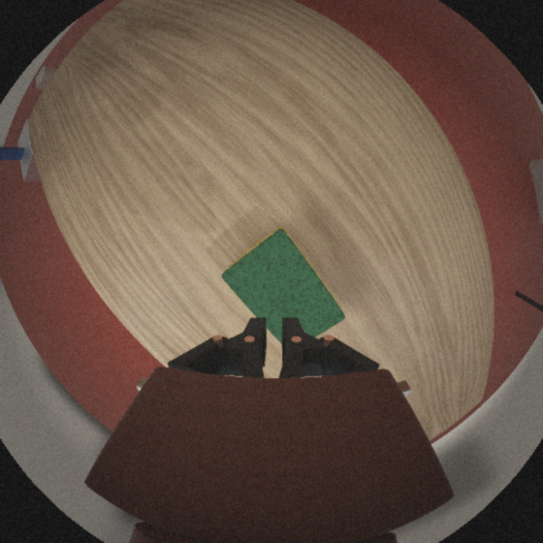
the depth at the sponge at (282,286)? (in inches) 6.8in
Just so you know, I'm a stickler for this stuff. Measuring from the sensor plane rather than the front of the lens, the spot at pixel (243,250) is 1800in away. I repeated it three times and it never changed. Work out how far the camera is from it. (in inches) I think there's been a mix-up: it looks like 7.8in, not 1800in.
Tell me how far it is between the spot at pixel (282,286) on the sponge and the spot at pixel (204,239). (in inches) 3.7in
